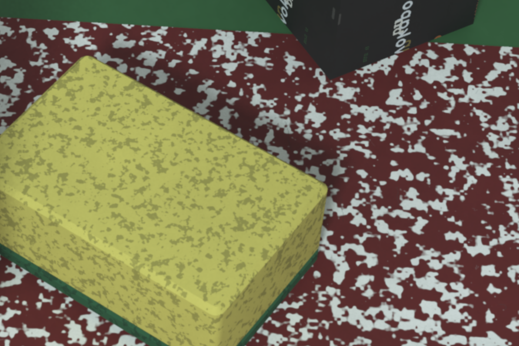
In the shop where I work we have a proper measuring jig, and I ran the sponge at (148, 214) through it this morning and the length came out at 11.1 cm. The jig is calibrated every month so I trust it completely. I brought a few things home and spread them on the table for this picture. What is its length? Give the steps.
Real size = 11.1 cm, as given
No estimate is needed, so the answer is 11.1 cm.
